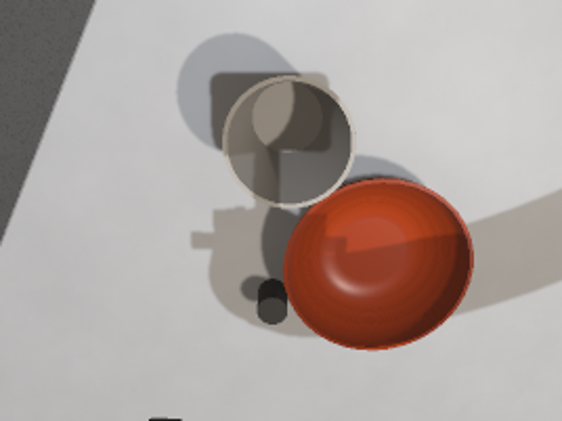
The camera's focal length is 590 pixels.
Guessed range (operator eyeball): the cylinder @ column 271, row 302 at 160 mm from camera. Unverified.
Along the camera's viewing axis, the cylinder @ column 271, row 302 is 473 mm out.
